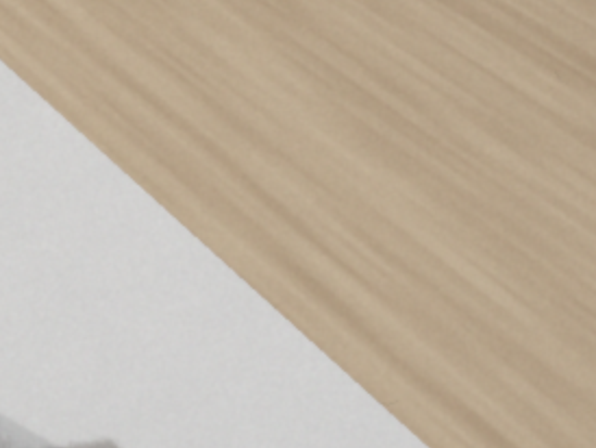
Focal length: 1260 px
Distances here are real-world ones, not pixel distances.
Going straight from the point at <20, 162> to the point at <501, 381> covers 17.2 centimeters.
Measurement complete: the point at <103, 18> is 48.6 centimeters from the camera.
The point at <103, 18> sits 48.6 centimeters from the camera.
